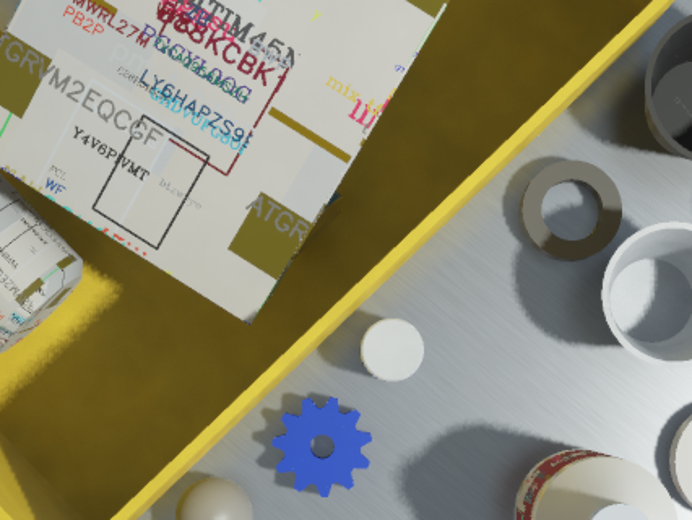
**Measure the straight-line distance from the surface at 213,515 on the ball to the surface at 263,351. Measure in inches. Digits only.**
3.7

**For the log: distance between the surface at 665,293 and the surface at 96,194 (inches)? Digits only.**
12.3

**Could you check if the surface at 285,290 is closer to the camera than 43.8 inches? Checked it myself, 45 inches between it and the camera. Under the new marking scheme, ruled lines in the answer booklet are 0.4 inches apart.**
No

